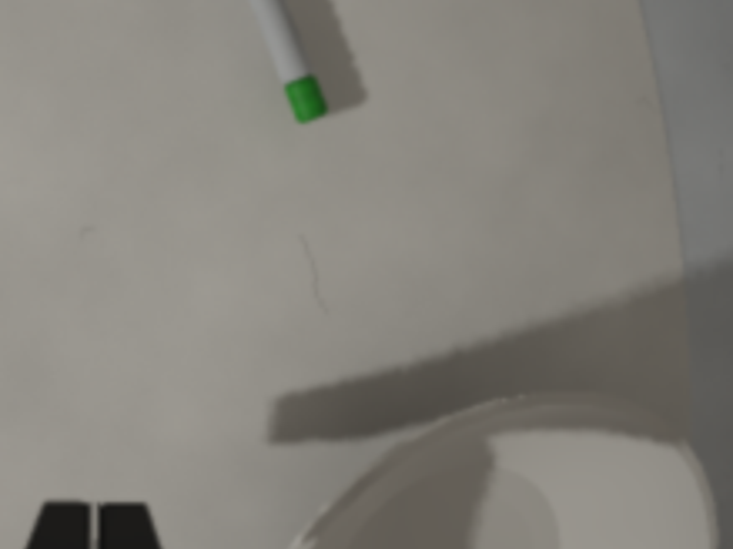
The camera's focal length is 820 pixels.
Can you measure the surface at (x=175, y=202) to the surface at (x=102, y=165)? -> 1.9 cm
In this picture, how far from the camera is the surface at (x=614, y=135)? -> 21.7 cm
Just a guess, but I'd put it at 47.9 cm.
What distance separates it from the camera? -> 21.7 cm
